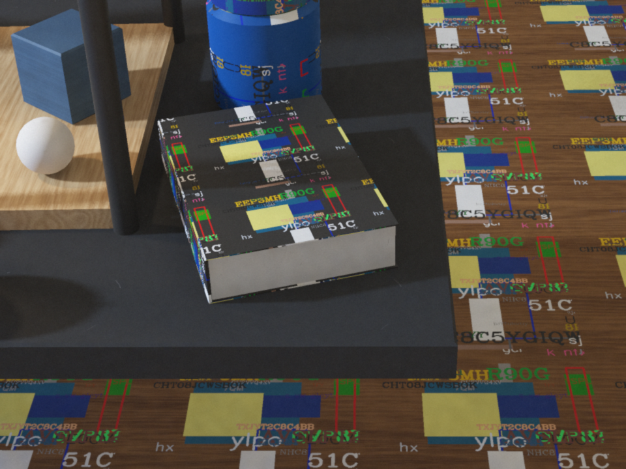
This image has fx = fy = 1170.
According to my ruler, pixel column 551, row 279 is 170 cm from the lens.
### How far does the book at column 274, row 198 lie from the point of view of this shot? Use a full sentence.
In camera coordinates, the book at column 274, row 198 has a depth of 69.8 cm.

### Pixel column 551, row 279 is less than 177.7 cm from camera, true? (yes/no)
Yes

